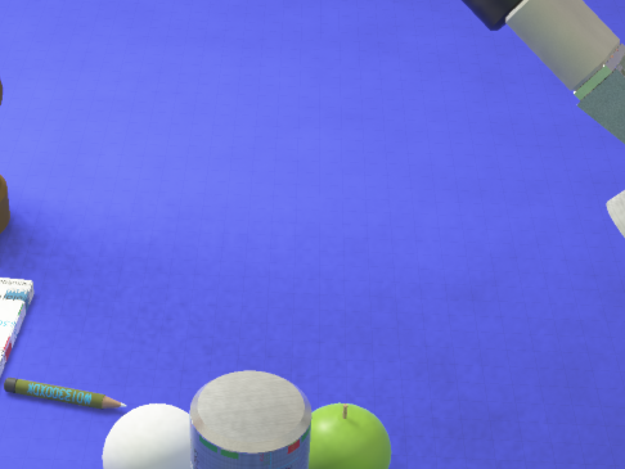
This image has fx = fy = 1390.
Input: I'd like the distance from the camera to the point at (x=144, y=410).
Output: Approx. 825 mm
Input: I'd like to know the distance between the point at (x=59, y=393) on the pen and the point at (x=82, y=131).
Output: Approx. 362 mm
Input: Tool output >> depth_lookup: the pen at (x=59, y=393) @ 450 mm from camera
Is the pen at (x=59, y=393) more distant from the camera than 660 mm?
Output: No
